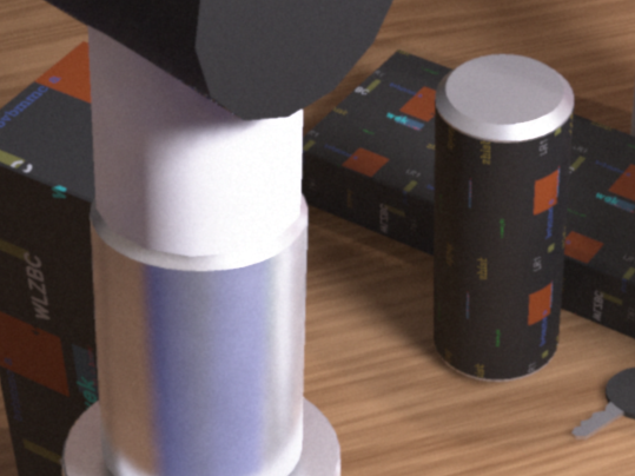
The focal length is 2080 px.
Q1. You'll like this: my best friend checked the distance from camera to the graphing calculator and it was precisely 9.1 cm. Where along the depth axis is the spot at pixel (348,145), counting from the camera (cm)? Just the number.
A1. 93.4

